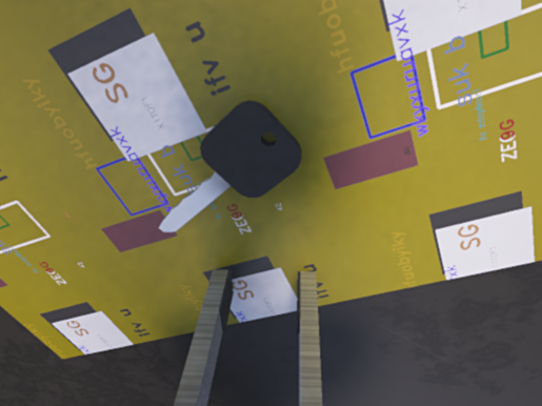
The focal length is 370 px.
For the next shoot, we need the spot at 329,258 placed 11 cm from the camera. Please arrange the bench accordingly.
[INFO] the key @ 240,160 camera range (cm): 10
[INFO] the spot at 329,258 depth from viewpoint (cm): 12
